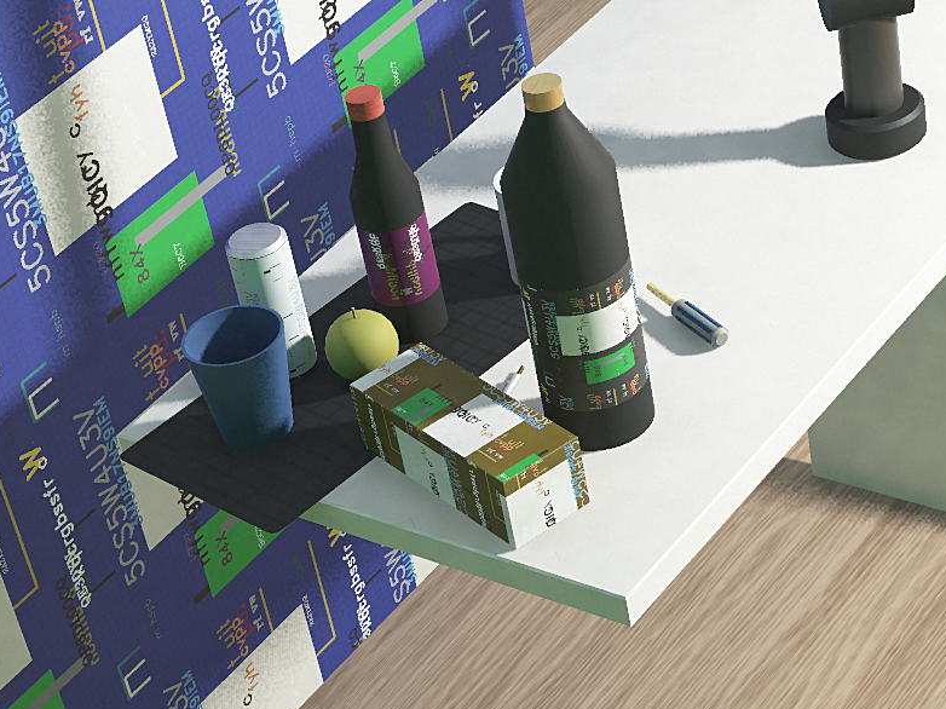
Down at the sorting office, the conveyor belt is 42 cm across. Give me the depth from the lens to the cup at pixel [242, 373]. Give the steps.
True size ≈ 7.7 cm
Opposite edges: (196, 382), (288, 373)
Size in the image = √((288 - 196)² + (382 - 373)²) = 92 px
Focal length ≈ 2610 px
Distance from the camera = focal length × true size / size in the image = 2610 × 7.7 / 92 = 218.4 cm
